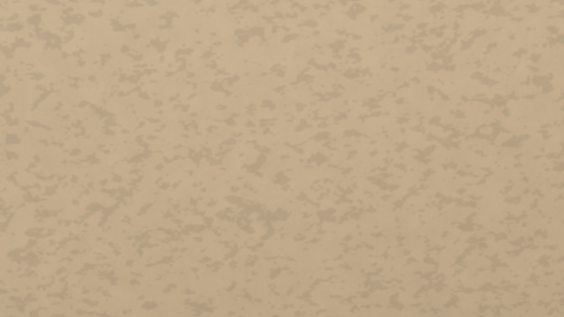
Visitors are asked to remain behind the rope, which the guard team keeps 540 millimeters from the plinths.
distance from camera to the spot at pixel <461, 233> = 570 millimeters
